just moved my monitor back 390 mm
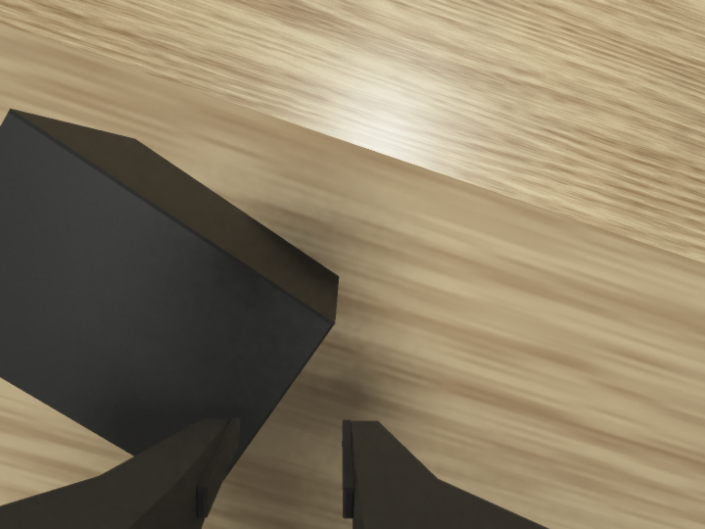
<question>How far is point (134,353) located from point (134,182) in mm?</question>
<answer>44</answer>
